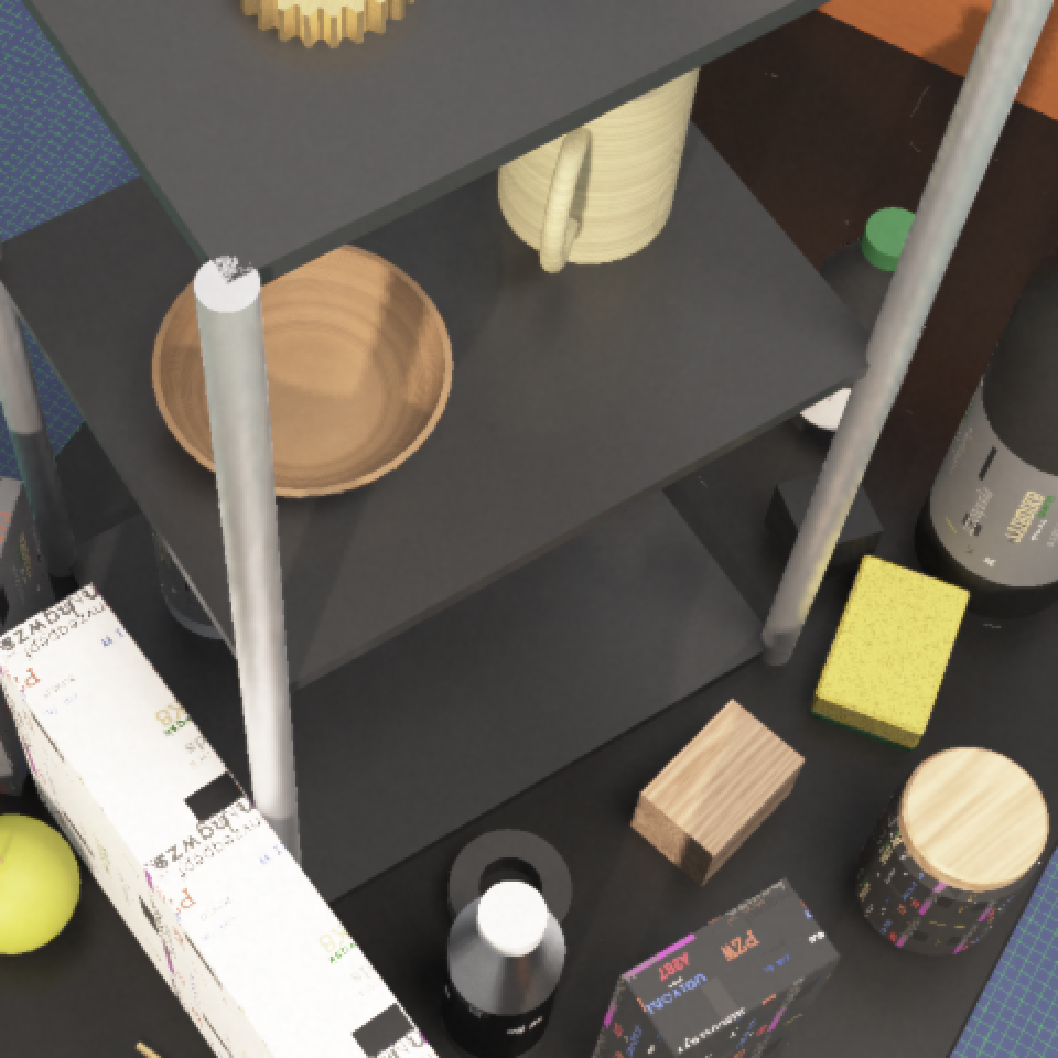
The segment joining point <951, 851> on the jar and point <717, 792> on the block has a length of 126 mm.
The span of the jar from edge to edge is 71 mm.
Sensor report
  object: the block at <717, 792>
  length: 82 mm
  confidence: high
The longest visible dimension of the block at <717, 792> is 82 mm.
